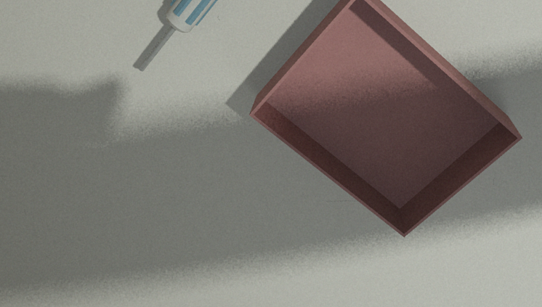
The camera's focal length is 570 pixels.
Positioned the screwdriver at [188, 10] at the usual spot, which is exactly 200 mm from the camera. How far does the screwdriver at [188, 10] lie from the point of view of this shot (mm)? According to the information above, 200 mm.
